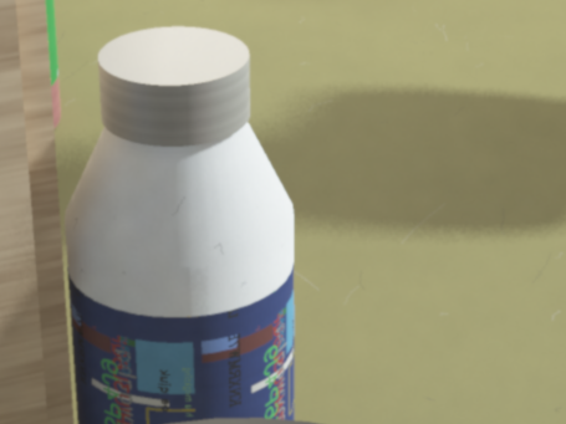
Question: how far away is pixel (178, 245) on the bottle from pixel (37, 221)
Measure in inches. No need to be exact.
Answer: 1 in

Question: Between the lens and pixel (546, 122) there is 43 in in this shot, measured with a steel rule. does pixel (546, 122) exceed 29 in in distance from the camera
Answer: Yes

